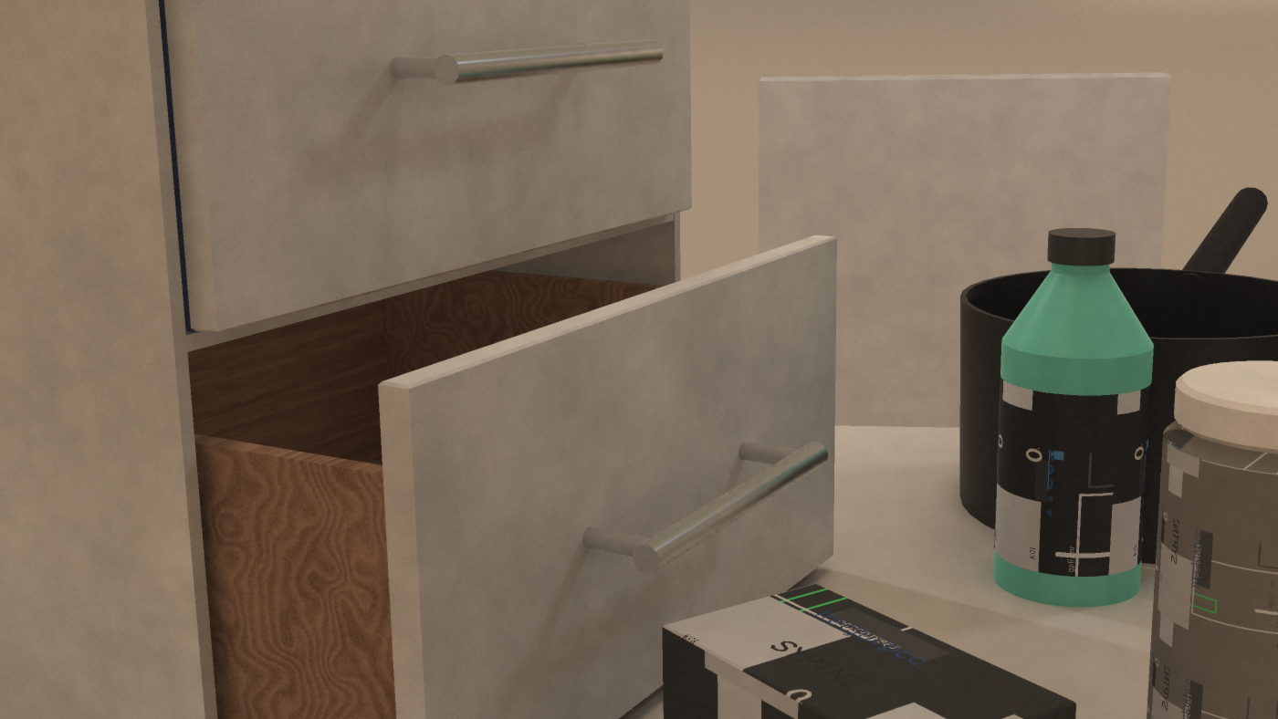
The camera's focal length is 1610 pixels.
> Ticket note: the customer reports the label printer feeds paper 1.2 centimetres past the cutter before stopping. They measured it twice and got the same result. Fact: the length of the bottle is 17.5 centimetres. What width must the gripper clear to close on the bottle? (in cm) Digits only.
6.7
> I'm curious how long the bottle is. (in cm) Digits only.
17.5
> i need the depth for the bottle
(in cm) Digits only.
73
